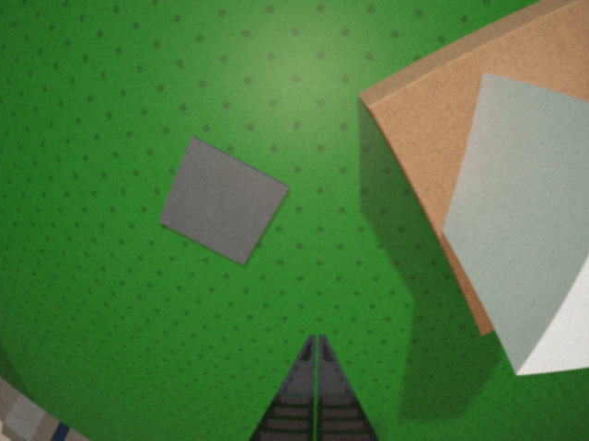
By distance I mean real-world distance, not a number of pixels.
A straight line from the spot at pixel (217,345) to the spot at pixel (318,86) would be 7.5 inches long.
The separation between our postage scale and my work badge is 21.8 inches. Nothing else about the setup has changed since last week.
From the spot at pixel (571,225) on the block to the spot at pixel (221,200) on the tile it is 6.3 inches.
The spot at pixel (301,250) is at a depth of 7.8 inches.
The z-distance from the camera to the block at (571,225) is 2.5 inches.
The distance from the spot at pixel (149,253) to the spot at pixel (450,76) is 7.5 inches.
